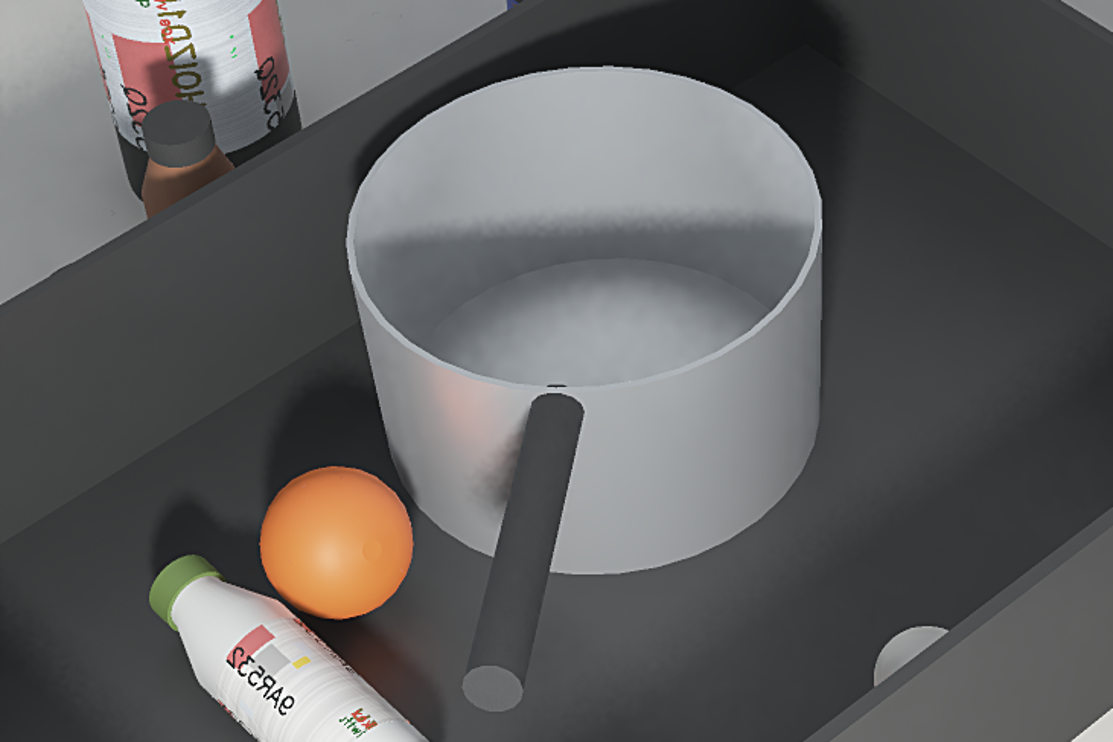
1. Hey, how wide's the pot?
~19.1 cm
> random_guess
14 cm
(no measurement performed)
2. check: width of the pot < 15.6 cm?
No
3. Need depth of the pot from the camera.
~138.4 cm
